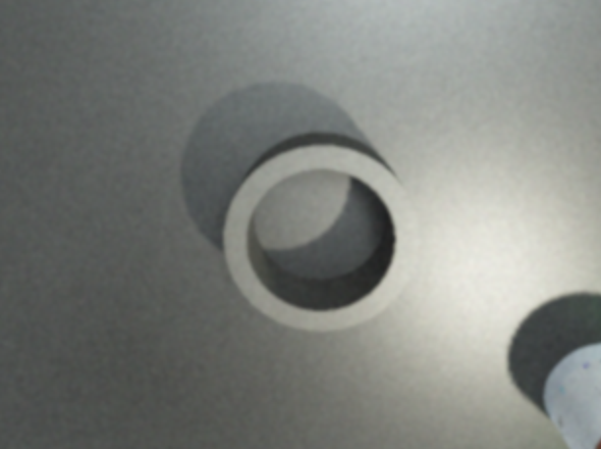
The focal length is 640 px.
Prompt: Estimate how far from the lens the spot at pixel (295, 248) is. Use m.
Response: 0.378

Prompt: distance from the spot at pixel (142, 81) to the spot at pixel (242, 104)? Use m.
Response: 0.056

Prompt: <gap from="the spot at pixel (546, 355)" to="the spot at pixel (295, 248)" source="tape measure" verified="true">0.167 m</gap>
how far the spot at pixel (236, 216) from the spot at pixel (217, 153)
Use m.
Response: 0.056

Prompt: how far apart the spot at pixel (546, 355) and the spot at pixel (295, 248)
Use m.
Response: 0.167

